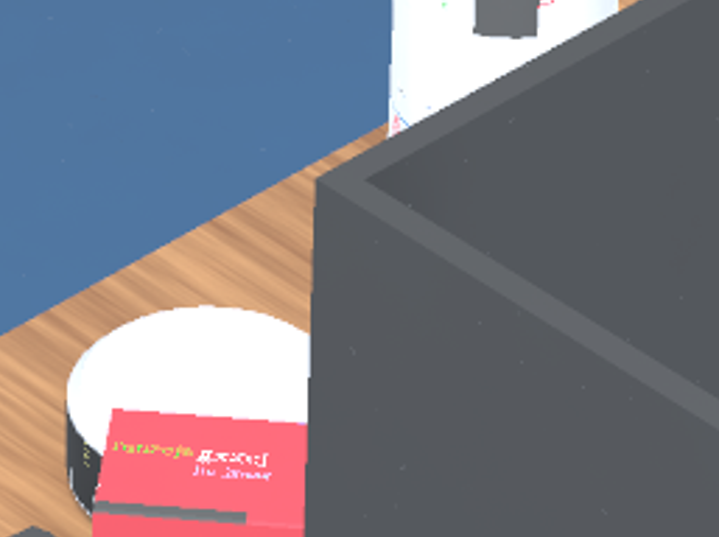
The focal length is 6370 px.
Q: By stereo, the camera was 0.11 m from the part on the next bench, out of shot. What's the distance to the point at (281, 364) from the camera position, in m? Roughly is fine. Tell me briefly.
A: I'd say 1.9 m.
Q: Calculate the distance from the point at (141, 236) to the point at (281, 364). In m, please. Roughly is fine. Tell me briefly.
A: It comes to 1.5 m.
